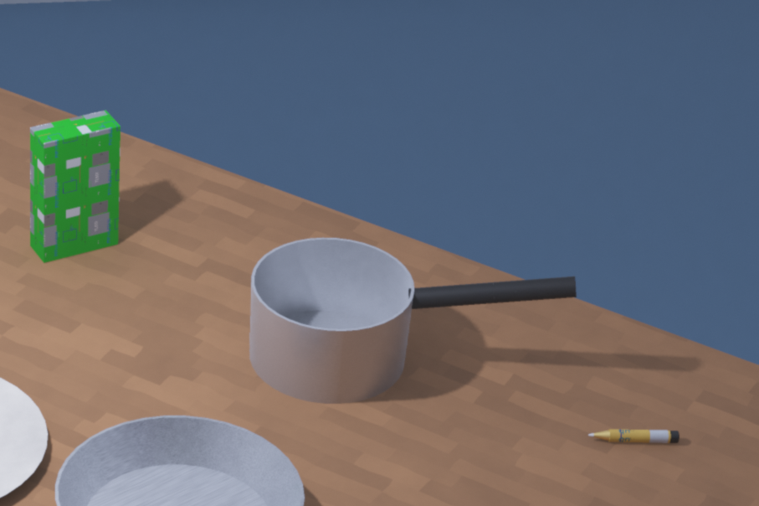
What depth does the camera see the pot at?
9.3 ft
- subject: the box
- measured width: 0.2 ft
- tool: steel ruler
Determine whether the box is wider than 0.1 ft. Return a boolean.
true
